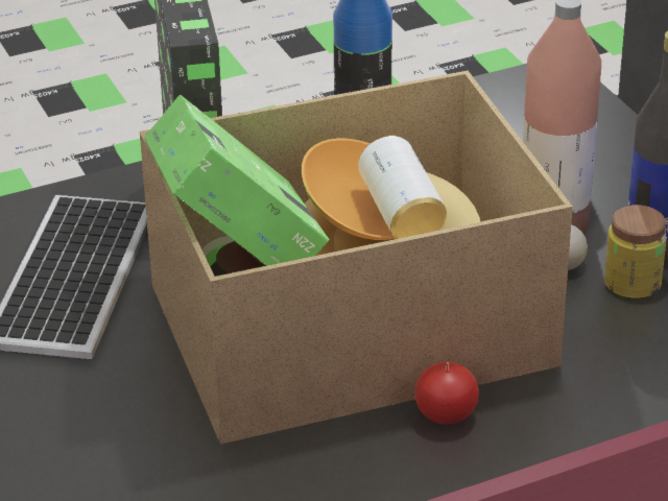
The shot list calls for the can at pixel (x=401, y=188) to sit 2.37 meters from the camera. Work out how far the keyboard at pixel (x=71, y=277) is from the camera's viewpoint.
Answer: Around 2.29 meters.
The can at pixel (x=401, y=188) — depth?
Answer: Around 2.11 meters.
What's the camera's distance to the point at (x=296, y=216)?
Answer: Around 2.01 meters.
